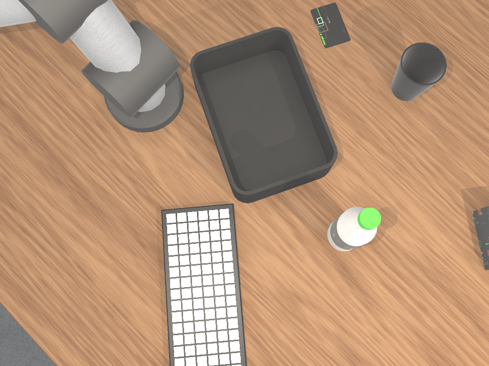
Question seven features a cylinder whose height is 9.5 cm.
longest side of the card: 8.3 cm.
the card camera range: 110.9 cm.
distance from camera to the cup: 105.4 cm.
